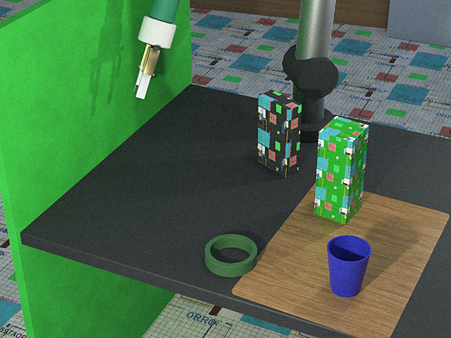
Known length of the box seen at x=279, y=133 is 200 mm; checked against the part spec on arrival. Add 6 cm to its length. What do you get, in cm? 26
